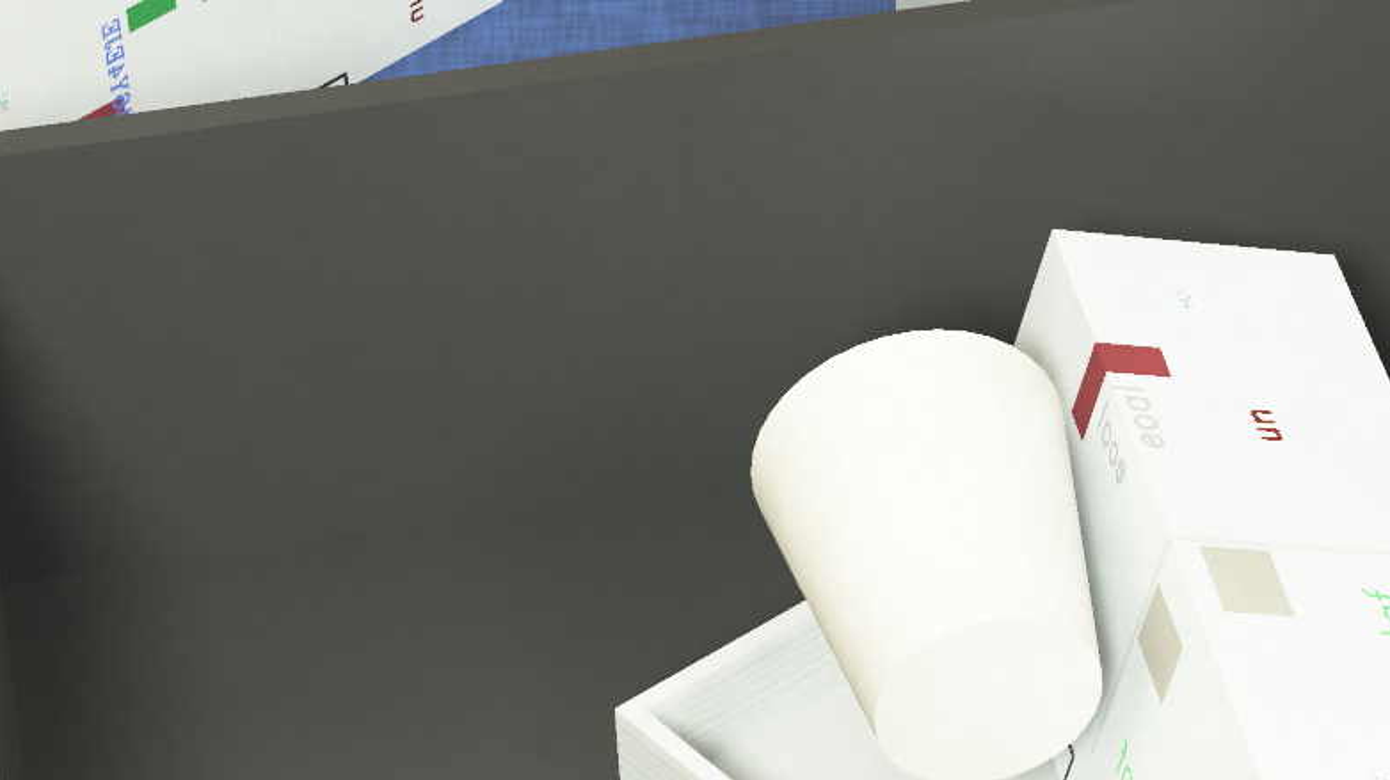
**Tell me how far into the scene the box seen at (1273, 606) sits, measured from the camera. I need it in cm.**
104.2 centimeters

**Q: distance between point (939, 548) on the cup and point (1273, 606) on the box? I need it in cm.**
6.8 centimeters

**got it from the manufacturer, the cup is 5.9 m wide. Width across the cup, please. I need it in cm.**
It looks closer to 5.9 centimeters, so I'd double-check that 5.9 m.

